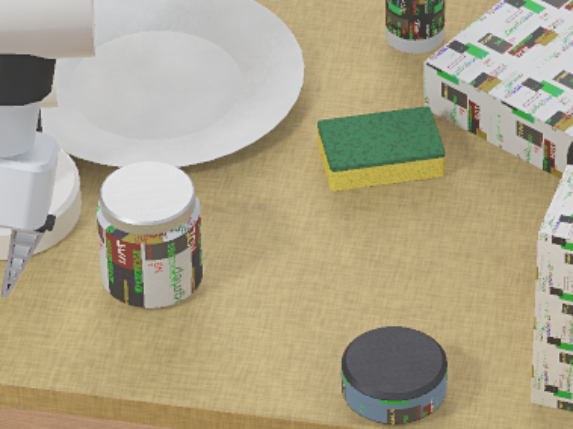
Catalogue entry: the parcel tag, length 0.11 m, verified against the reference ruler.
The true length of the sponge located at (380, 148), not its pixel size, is 0.1 m.
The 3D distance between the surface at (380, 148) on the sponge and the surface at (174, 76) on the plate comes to 0.22 m.
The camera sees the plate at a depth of 3.02 m.
